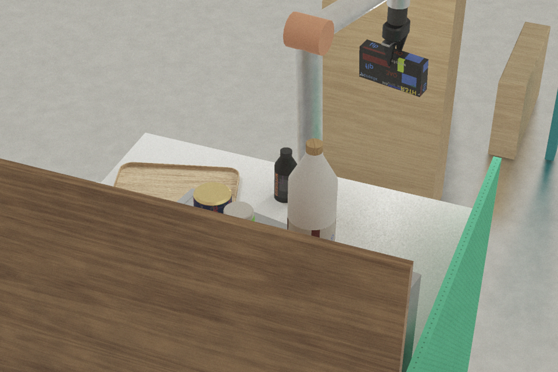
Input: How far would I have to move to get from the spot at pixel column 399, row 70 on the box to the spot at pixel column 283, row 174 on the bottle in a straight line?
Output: 39 centimetres
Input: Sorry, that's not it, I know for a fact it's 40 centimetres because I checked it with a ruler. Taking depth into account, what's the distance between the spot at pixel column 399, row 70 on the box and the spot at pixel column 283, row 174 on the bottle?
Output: 40 centimetres
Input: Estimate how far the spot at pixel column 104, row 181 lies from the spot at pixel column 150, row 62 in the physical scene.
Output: 226 centimetres
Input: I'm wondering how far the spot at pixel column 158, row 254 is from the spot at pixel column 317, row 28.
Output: 60 centimetres
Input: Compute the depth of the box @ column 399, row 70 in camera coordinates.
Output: 284 centimetres
